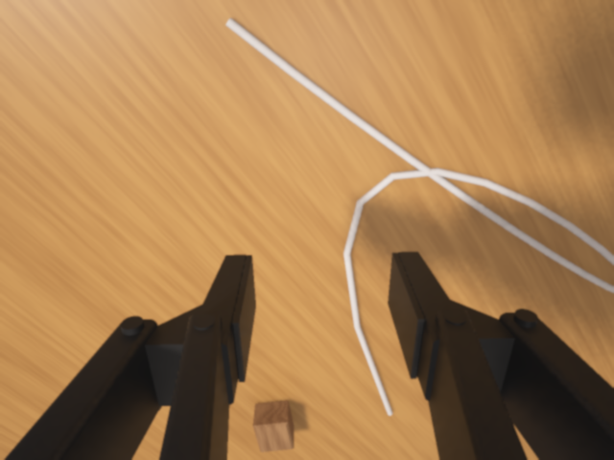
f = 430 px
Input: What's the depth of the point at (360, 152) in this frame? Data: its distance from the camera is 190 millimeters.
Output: 190 millimeters
